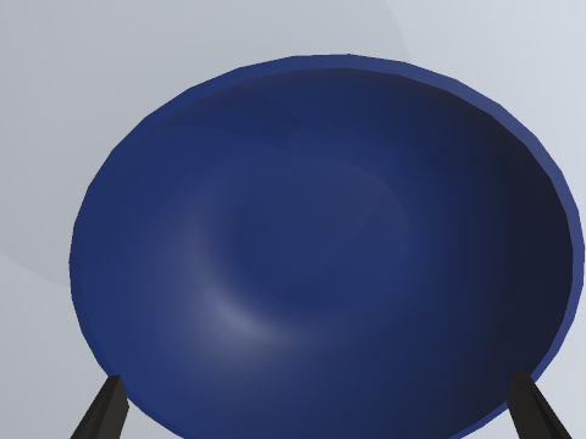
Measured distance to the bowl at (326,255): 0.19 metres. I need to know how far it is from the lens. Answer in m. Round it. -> 0.19 metres
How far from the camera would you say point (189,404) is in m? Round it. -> approximately 0.19 metres
